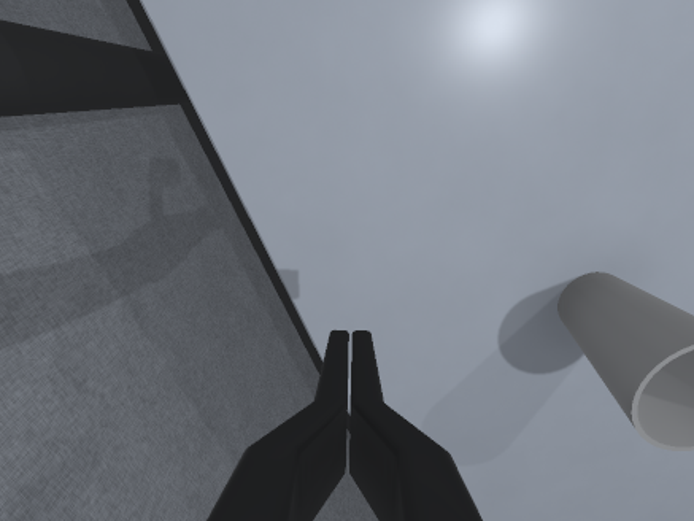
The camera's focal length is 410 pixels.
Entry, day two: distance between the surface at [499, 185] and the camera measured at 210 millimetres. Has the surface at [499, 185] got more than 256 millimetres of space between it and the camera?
No.

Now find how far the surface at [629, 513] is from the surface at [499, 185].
About 275 millimetres.

